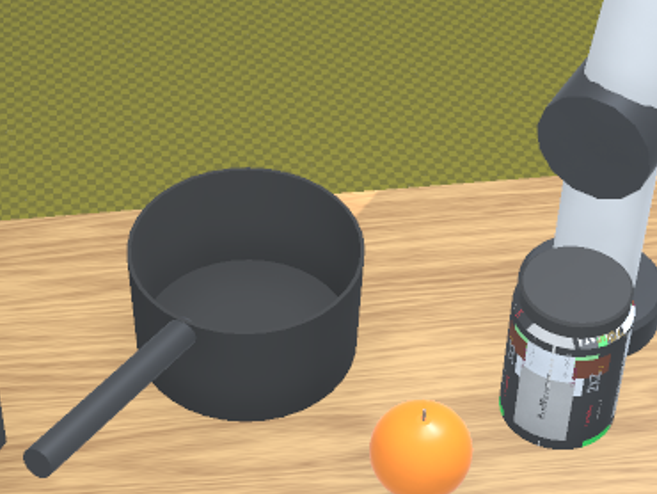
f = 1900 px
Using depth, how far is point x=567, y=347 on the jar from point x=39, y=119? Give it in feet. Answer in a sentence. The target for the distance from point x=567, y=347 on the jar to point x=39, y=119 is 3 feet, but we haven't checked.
In the real scene, point x=567, y=347 on the jar and point x=39, y=119 are separated by 6 feet, point to point.
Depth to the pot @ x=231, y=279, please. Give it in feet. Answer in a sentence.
Seen from the camera, the pot @ x=231, y=279 lies at a depth of 5 feet.
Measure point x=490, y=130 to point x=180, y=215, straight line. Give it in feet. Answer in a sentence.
Point x=490, y=130 and point x=180, y=215 are 5 feet apart.
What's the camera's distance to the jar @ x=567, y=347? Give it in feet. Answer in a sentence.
Along the camera's viewing axis, the jar @ x=567, y=347 is 4 feet out.
